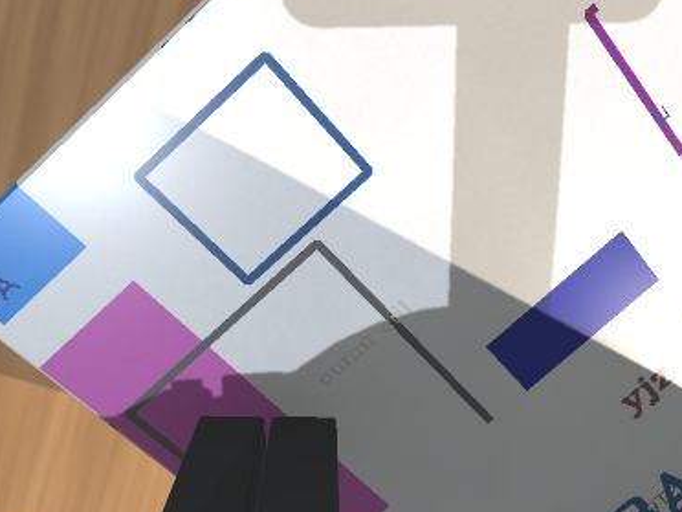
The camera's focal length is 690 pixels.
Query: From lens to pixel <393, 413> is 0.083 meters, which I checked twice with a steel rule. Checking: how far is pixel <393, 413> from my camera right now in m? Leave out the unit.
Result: 0.083
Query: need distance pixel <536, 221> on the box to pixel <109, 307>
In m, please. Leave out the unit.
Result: 0.048
